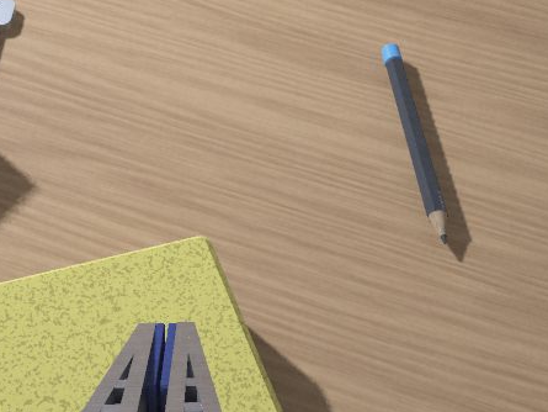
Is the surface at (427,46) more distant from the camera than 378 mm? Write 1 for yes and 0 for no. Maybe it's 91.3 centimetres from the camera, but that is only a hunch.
0.
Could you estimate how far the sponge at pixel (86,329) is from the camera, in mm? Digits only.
182
